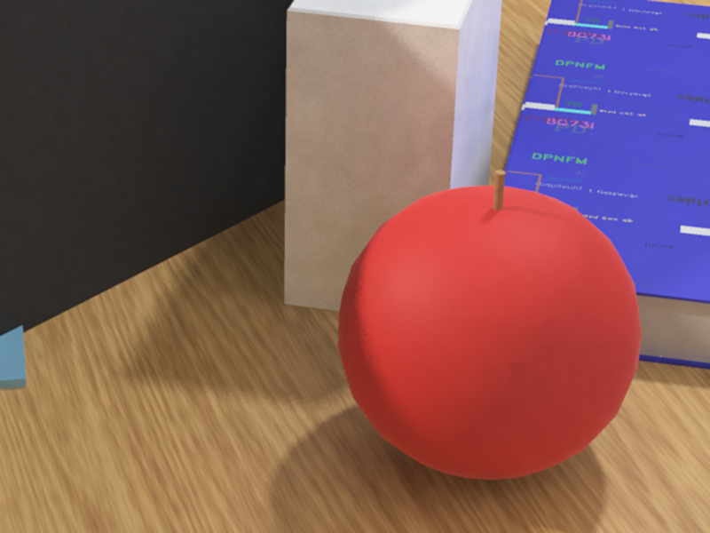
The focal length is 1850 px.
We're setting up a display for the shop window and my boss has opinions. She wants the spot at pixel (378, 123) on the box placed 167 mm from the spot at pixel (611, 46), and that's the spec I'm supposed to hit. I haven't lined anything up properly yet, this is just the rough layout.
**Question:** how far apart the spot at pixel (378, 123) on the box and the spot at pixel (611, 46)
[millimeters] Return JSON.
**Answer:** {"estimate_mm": 187}

